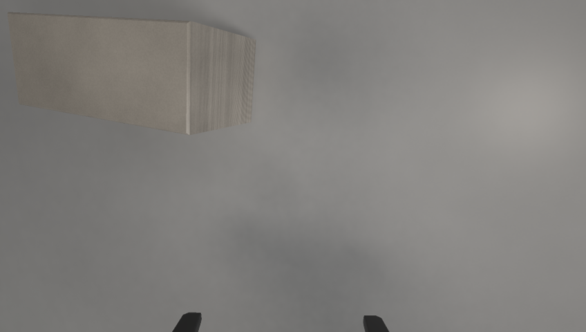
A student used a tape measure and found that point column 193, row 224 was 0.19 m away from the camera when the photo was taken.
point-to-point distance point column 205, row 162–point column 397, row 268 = 0.11 m
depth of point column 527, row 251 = 0.13 m
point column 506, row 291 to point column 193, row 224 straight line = 0.16 m
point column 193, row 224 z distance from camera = 0.19 m
